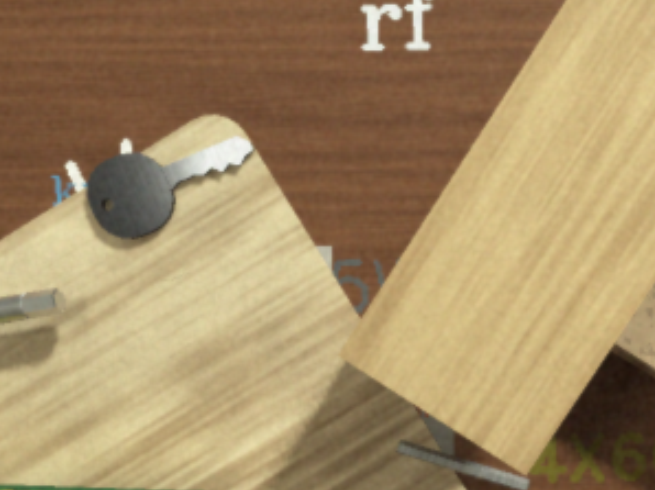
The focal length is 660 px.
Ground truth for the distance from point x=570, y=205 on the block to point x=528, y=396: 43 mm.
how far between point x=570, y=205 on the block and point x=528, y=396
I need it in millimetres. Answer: 43 mm
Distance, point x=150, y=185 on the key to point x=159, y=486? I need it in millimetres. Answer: 98 mm
